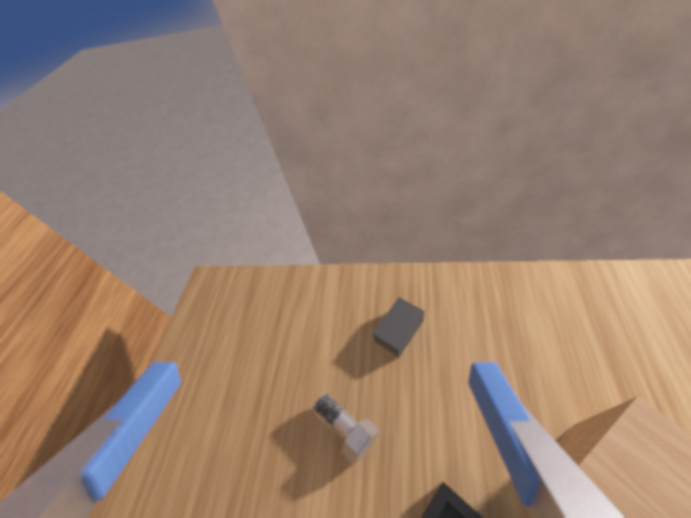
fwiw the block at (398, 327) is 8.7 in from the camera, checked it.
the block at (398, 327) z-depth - 8.7 in.
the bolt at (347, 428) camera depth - 7.4 in.
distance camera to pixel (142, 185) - 71 in.
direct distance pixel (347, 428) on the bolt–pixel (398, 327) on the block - 2.8 in.
